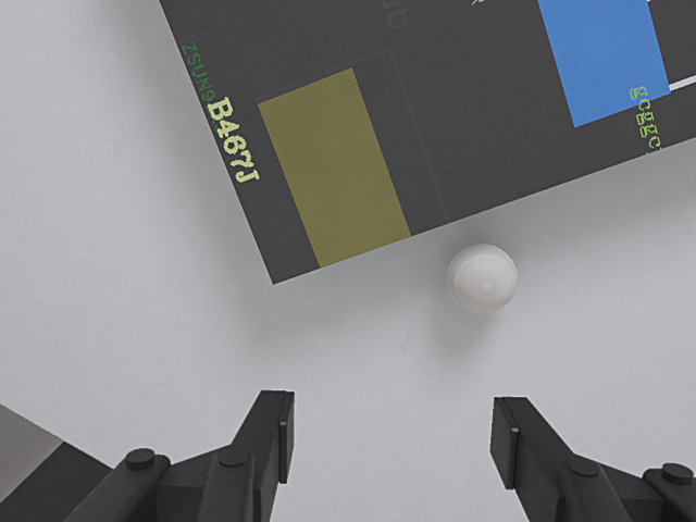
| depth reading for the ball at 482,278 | 21.5 centimeters |
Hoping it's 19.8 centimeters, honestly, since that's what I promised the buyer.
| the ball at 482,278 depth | 21.5 centimeters |
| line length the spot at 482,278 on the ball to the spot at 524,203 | 4 centimeters |
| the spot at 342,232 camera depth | 20.9 centimeters |
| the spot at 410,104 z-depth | 19.9 centimeters |
